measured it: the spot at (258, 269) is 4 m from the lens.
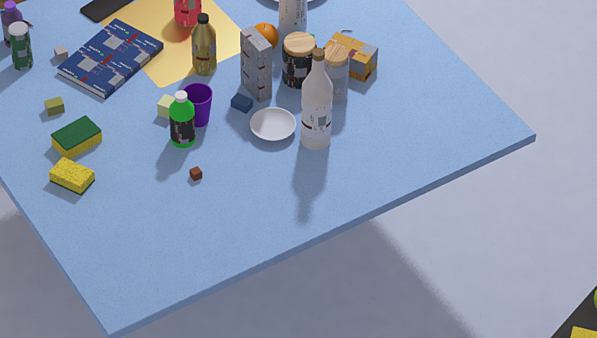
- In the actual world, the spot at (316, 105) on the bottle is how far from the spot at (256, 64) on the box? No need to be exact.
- 0.2 m
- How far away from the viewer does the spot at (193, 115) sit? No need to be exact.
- 4.2 m
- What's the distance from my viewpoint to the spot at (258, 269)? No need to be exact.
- 4 m
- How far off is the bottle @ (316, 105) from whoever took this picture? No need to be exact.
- 4.1 m
